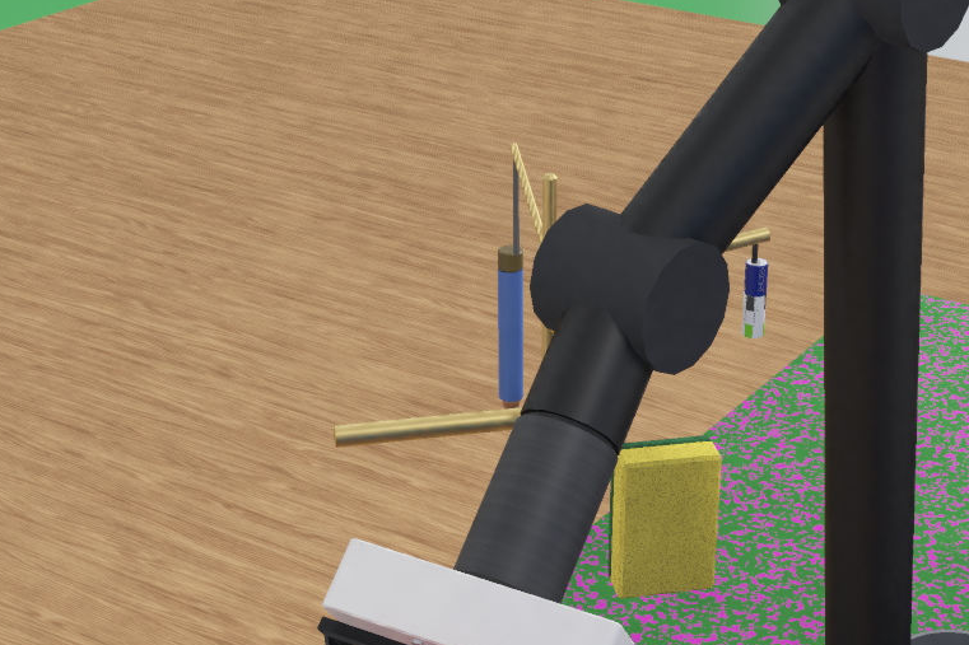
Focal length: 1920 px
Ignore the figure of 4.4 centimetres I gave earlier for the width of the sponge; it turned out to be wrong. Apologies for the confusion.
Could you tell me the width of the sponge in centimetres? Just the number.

5.9

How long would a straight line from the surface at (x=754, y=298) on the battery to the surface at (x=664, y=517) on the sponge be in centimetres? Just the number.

21.8

